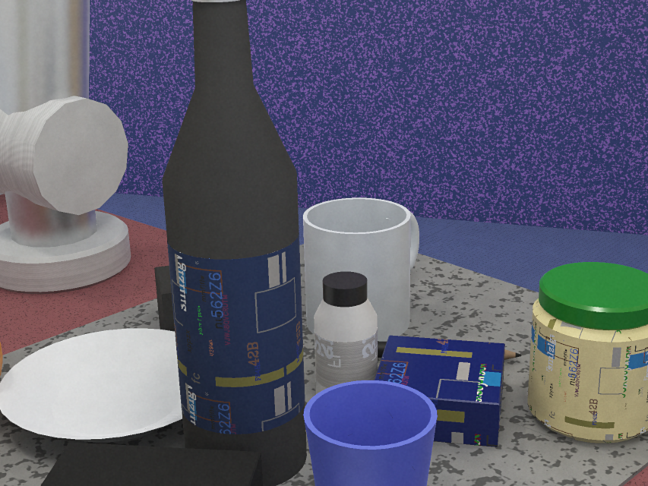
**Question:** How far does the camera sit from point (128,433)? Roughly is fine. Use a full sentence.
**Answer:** Relative to the camera, point (128,433) sits at a depth of 25 in.

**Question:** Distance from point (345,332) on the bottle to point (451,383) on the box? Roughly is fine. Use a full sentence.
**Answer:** Measured in 3D, the distance from point (451,383) on the box to point (345,332) on the bottle is 3 in.

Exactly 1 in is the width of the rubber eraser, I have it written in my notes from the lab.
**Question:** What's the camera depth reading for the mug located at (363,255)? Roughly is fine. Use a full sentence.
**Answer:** Measured from the camera, the mug located at (363,255) is 30 in away.

